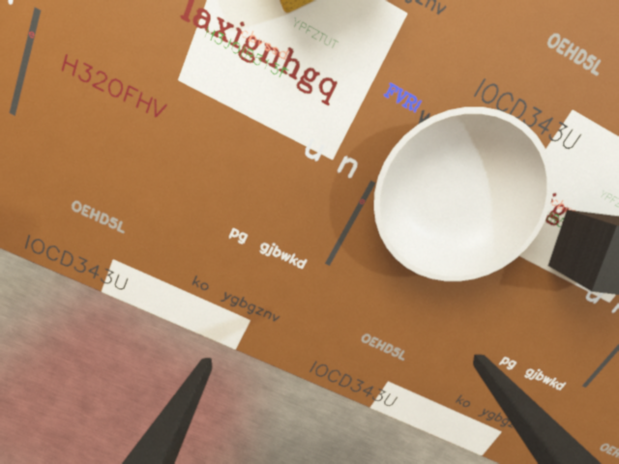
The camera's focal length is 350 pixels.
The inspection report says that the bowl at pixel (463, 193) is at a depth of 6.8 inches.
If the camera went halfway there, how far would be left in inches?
3.4 inches.

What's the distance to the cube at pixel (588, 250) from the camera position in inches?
6.3 inches.

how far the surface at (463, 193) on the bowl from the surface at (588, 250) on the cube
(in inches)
2.4 inches.

